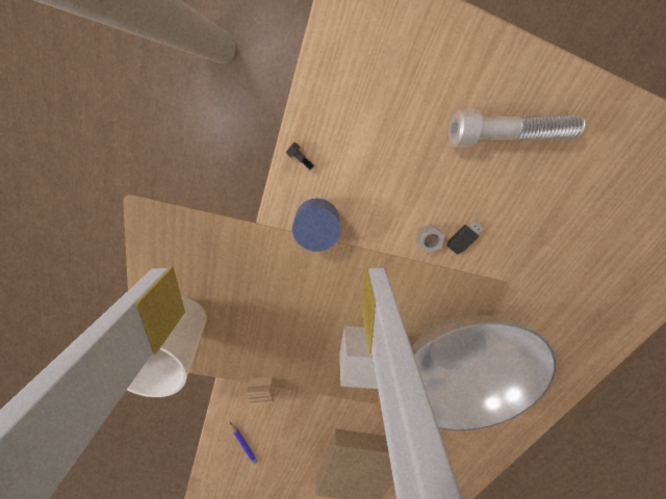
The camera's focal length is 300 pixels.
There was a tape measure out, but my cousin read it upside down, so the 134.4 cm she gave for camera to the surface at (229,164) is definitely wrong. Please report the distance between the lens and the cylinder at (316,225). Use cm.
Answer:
29.2
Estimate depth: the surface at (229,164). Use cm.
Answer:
105.4
